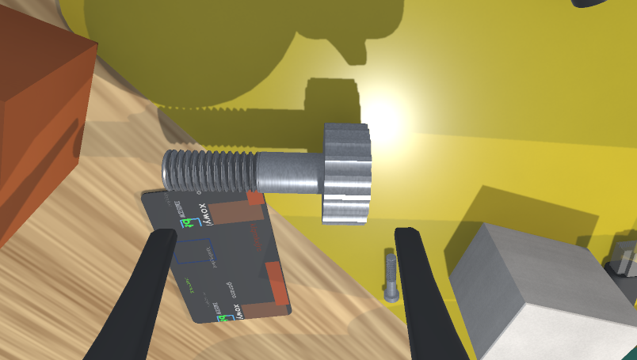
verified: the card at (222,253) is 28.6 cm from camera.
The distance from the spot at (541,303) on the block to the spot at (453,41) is 14 cm.
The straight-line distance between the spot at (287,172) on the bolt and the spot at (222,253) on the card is 10.2 cm.
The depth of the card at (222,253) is 28.6 cm.
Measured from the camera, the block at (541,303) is 22.1 cm away.
